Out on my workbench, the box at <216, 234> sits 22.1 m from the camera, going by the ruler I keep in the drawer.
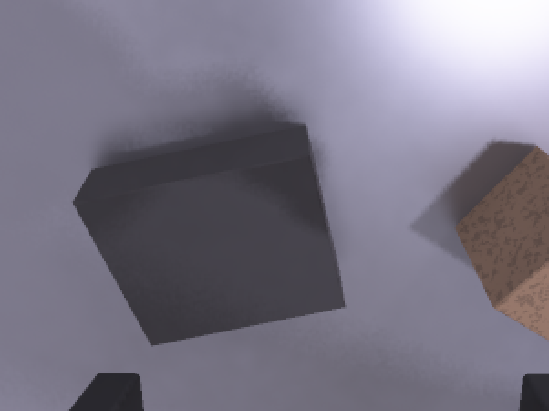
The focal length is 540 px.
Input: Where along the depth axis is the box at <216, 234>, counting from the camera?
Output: 22.1 m can't be right. It looks like about 22.1 centimeters.
